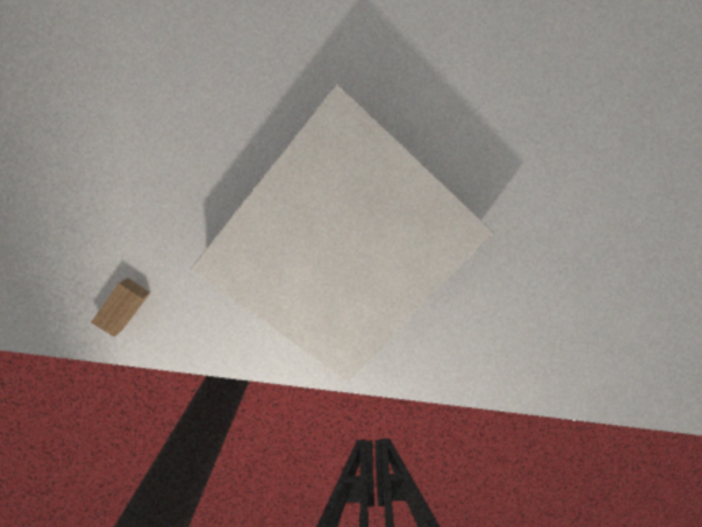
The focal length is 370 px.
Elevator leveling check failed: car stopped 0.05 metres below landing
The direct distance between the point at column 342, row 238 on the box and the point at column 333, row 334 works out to 0.1 metres.
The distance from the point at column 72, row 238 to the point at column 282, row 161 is 0.23 metres.
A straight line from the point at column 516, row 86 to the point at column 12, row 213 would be 0.48 metres long.
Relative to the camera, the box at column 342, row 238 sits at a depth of 0.33 metres.
